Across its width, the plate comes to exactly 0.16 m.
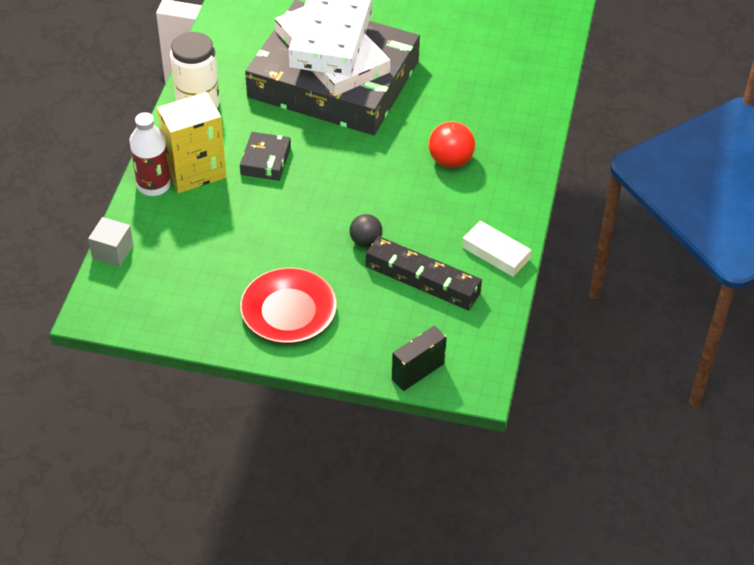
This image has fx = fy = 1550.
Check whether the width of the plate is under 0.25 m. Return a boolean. True
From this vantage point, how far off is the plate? Roughly 2.63 m
